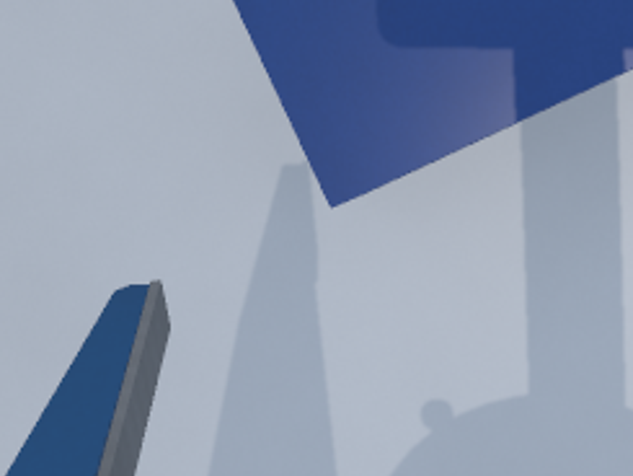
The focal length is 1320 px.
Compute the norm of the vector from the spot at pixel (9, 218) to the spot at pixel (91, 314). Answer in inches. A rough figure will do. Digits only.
1
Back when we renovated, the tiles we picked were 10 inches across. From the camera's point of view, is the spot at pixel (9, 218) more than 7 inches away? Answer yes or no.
yes
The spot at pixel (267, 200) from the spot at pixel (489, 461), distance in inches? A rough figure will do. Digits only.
2
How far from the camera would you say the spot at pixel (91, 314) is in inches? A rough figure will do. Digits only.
9
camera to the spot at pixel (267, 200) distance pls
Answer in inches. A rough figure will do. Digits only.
9
